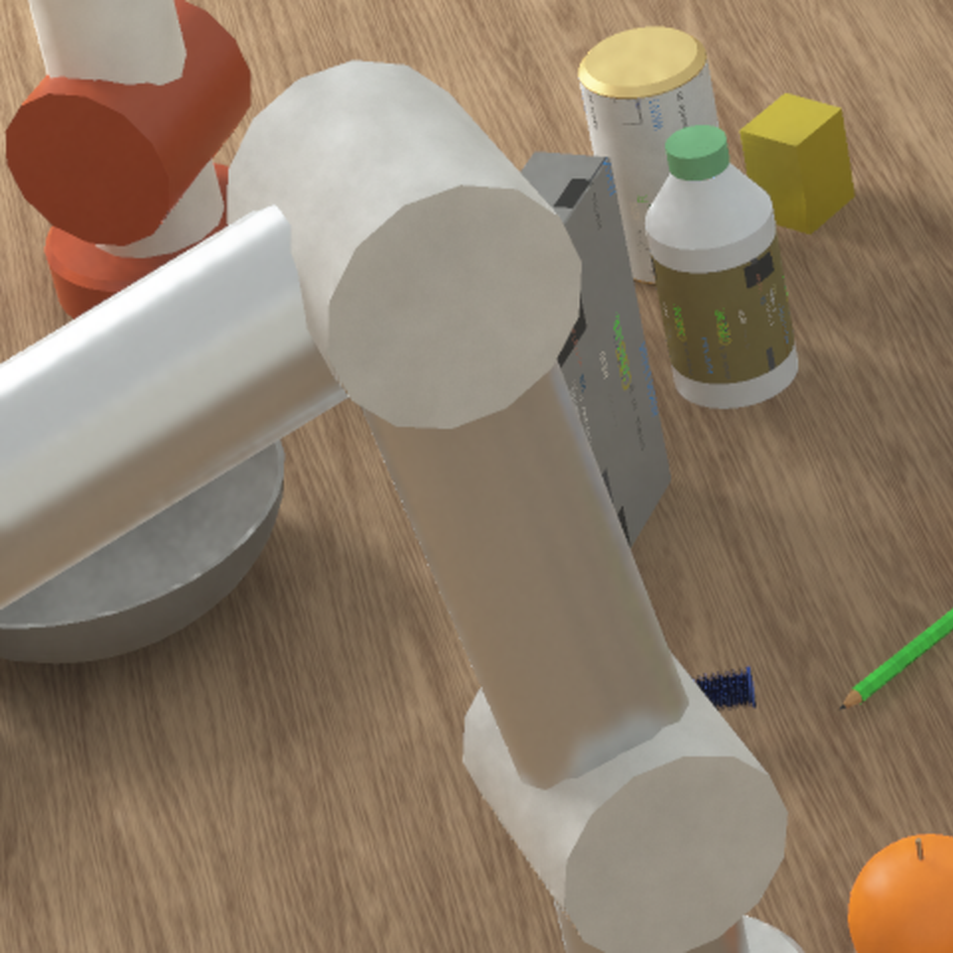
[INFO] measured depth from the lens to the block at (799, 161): 224 cm
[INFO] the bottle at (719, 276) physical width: 6 cm
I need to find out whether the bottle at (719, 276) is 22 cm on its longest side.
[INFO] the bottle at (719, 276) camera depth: 211 cm
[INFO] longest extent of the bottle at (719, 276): 14 cm
